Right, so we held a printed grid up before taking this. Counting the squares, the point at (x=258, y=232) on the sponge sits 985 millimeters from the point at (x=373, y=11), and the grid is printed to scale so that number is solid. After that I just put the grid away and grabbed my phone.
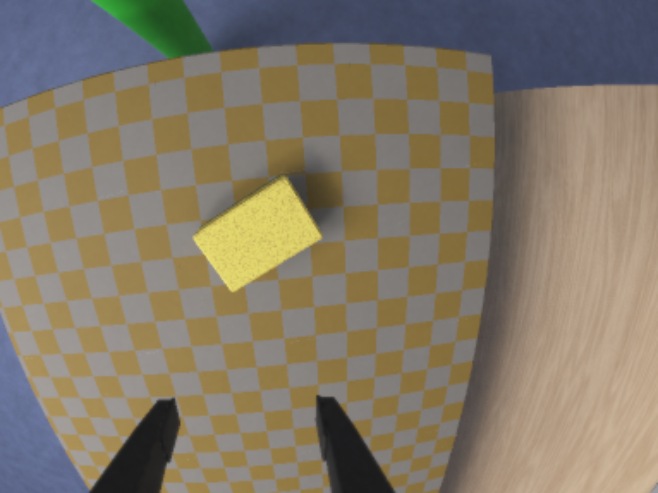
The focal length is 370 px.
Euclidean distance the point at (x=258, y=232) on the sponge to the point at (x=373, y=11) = 985 millimeters.
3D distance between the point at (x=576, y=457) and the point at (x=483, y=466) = 393 millimeters.
